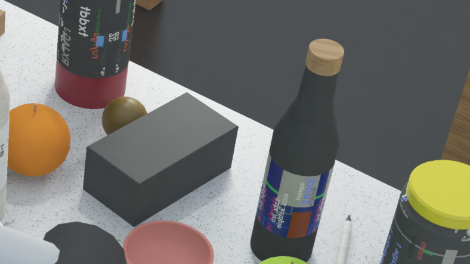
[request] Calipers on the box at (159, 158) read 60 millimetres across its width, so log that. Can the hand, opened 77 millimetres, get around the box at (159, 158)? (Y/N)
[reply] Y
